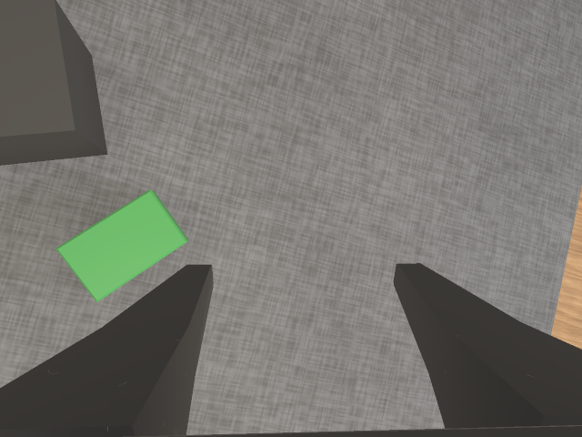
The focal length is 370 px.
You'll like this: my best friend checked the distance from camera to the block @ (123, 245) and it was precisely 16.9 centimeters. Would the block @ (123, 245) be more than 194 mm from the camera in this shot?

No

